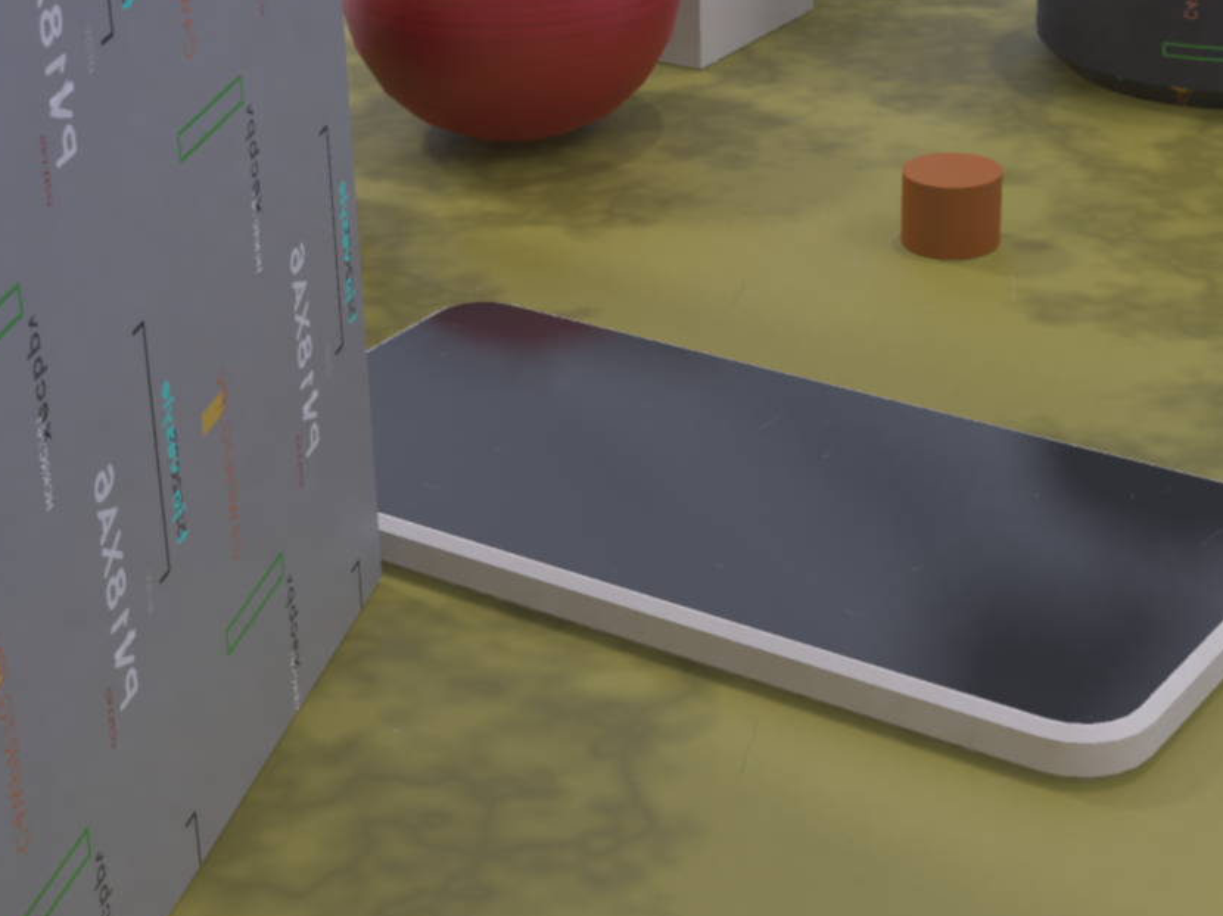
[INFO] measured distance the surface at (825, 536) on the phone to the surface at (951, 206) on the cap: 125 millimeters
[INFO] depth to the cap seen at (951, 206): 508 millimeters
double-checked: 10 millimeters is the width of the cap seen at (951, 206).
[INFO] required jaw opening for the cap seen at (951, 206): 10 millimeters
